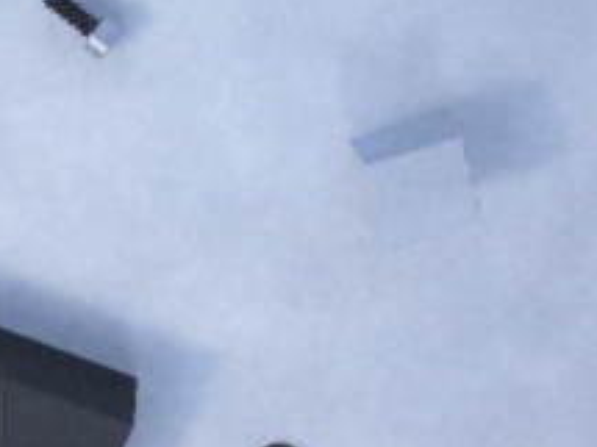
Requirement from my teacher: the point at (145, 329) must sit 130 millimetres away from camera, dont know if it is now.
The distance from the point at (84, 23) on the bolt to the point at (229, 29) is 65 millimetres.
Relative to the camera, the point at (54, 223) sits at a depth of 402 millimetres.
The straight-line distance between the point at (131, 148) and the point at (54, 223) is 53 millimetres.
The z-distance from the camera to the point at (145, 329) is 428 millimetres.
